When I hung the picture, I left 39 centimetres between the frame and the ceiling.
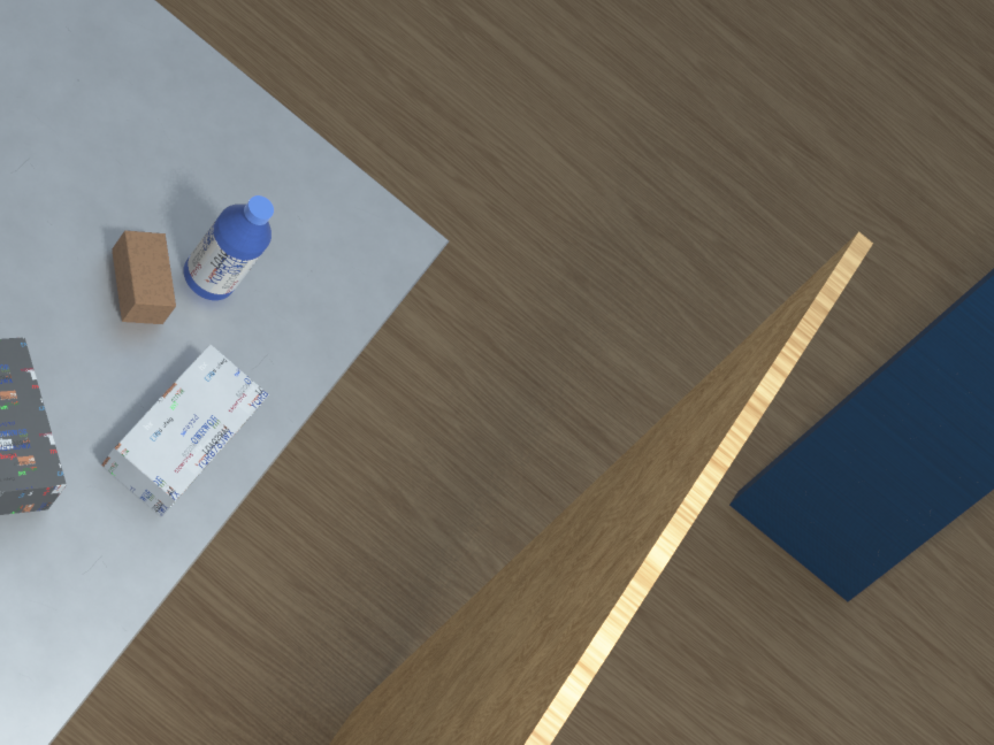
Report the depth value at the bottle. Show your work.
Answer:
Real size ≈ 6.1 cm
Edges: (209, 229), (253, 263)
Size in pixels = √((253 - 209)² + (263 - 229)²) = 56 px
Focal length ≈ 3080 px
Depth = focal length × real size / size in pixels = 3080 × 6.1 / 56 = 335.5 cm
